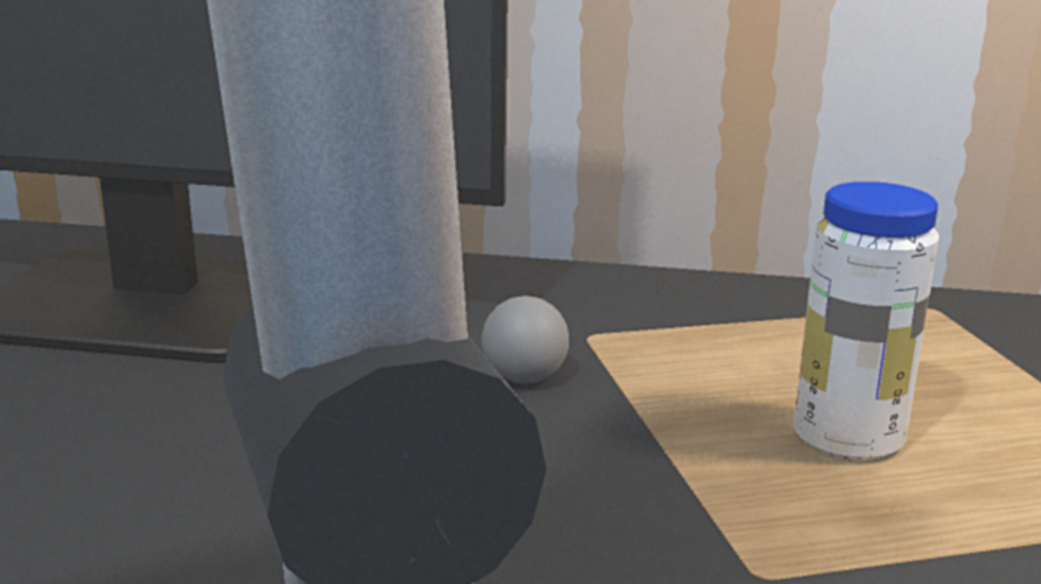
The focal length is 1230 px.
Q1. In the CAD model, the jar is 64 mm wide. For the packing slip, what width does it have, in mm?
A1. 64 mm

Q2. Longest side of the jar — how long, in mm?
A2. 160 mm

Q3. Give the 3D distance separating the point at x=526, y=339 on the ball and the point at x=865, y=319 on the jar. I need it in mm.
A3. 211 mm

